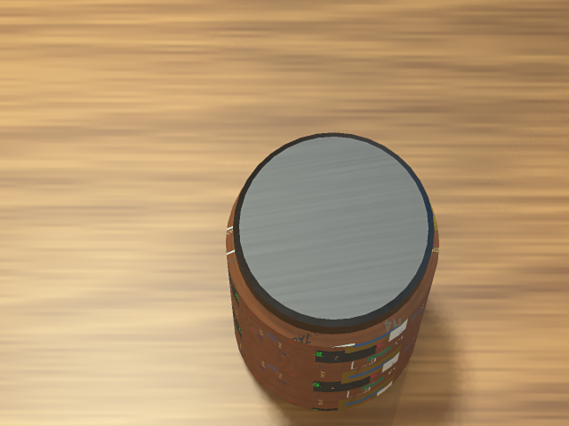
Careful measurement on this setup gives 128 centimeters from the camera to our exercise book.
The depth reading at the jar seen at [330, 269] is 70 centimeters.
